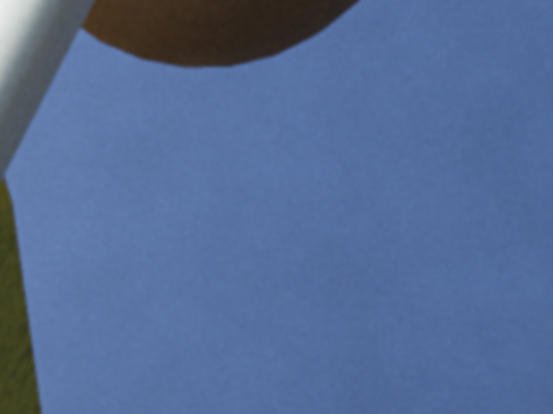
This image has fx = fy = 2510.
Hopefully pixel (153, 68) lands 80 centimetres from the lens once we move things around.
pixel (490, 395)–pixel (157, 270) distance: 8.7 centimetres
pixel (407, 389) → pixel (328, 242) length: 4.2 centimetres
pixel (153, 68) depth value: 63.4 centimetres
